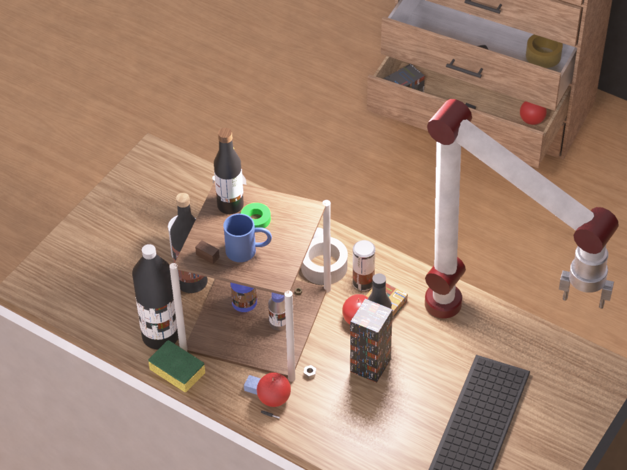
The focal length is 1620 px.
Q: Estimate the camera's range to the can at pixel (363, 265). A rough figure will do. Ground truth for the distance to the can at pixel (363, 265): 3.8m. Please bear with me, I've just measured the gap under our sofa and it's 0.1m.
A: 3.8m.
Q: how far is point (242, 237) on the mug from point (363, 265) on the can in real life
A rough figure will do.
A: Around 0.4m.
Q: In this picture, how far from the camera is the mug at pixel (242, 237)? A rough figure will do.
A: Around 3.5m.
